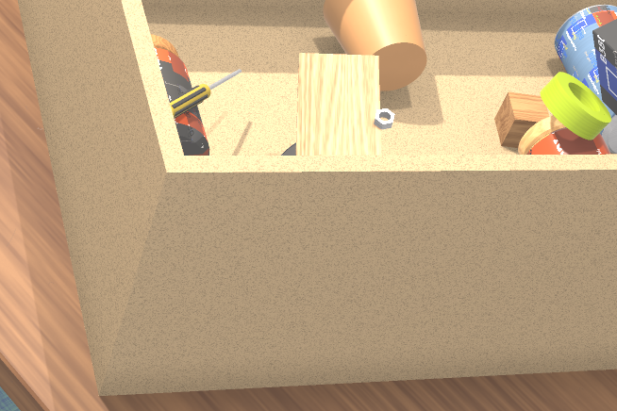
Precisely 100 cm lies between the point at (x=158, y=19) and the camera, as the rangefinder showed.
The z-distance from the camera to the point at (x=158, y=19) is 100 cm.
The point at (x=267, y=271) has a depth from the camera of 75.4 cm.
